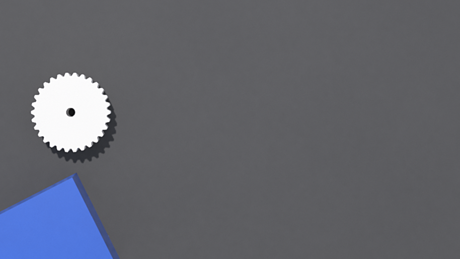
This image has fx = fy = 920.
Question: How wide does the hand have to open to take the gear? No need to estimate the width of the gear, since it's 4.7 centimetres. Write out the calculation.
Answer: Real size ≈ 4.7 cm (from the question)
There's nothing to calculate: the width is 4.7 cm.
